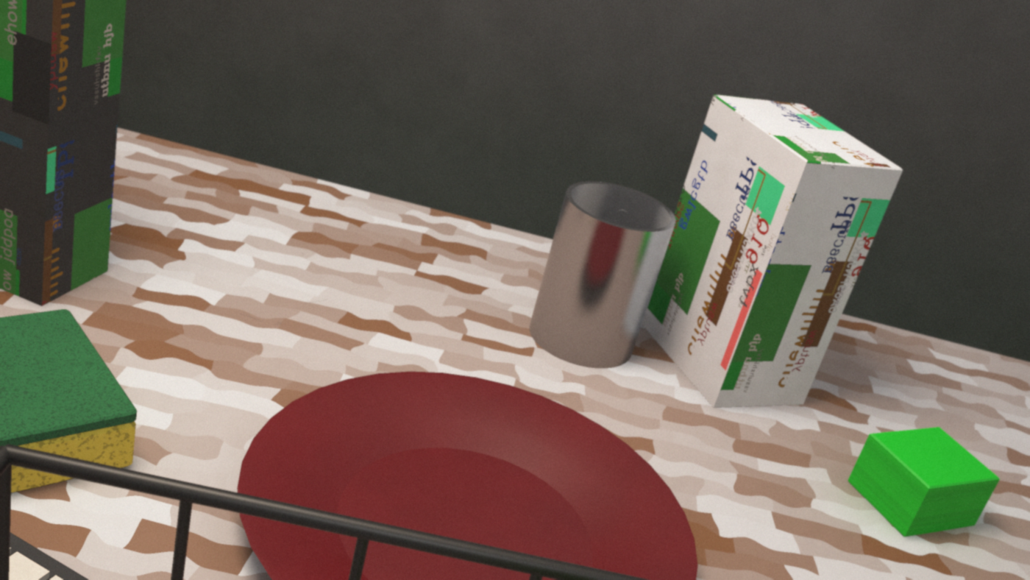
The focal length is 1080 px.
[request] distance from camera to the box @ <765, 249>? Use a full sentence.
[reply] The camera sees the box @ <765, 249> at a depth of 60 cm.
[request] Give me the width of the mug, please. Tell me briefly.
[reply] The width across the mug works out to 6.5 cm.
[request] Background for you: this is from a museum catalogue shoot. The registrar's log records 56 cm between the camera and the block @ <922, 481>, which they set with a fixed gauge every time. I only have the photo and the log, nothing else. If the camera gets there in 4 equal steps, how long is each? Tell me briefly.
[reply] That would be 14 cm.
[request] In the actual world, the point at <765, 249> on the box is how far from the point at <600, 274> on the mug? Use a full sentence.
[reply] The point at <765, 249> on the box and the point at <600, 274> on the mug are 9.3 cm apart.
